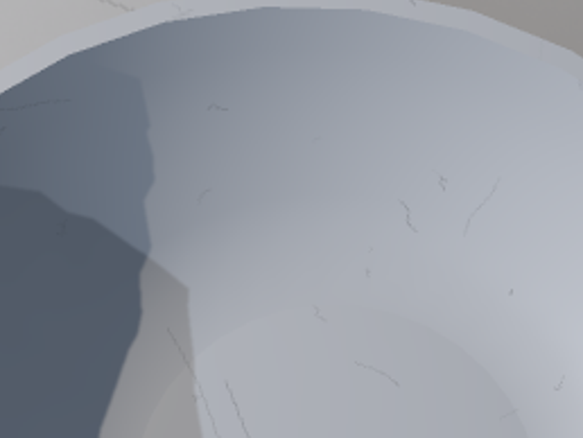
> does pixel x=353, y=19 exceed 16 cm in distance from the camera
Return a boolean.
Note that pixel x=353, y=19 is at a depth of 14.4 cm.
False
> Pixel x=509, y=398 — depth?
17.1 cm.
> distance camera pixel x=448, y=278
The camera is 17.1 cm from pixel x=448, y=278.
